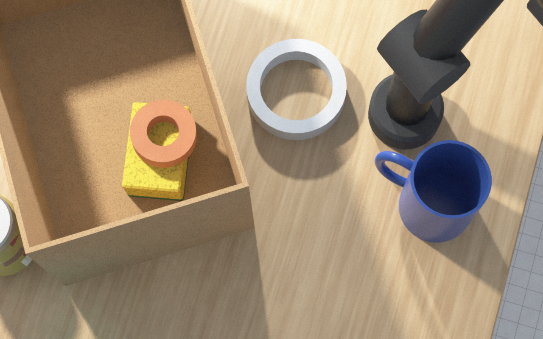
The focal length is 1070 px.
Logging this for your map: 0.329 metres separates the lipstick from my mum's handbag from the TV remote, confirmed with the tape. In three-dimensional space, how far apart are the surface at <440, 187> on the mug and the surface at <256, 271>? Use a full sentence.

In the real scene, the surface at <440, 187> on the mug and the surface at <256, 271> are separated by 0.207 metres, point to point.

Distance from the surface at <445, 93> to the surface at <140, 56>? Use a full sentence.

Taking depth into account, the surface at <140, 56> and the surface at <445, 93> are 0.326 metres apart.

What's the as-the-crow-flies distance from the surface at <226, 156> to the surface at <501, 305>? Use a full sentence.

The distance from the surface at <226, 156> to the surface at <501, 305> is 0.977 metres.

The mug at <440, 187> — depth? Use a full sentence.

The distance between the lens and the mug at <440, 187> is 1.098 metres.

